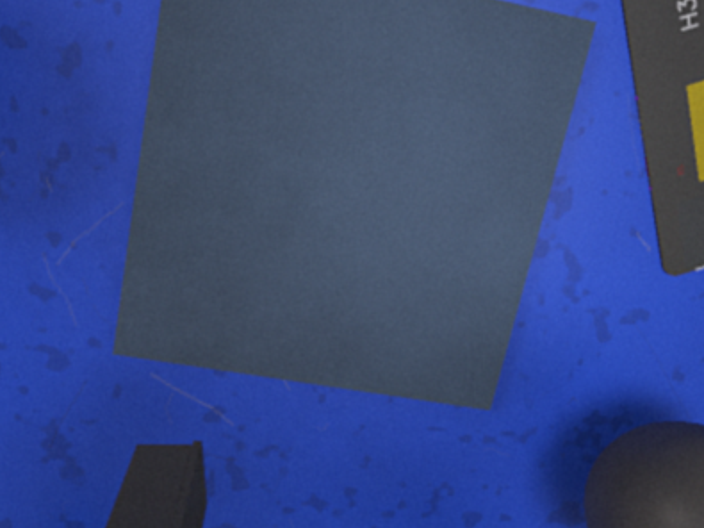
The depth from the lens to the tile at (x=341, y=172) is 129 mm.
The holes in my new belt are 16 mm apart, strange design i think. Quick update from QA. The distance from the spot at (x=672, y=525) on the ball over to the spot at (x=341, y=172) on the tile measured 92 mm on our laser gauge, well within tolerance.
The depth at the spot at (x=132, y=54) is 120 mm.
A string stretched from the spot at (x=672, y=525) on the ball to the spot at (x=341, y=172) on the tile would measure 92 mm.
